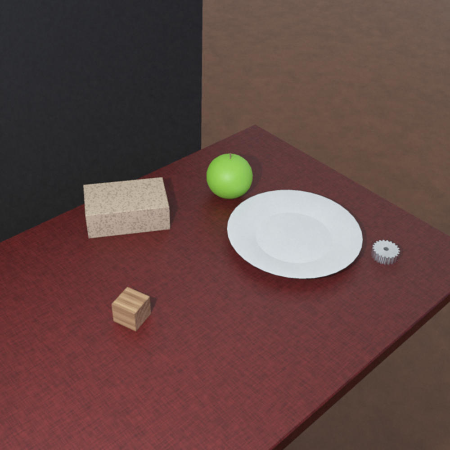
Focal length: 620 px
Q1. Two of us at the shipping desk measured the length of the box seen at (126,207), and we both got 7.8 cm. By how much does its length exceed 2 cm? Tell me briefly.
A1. Going by the figure you gave, it's 5.8 cm.

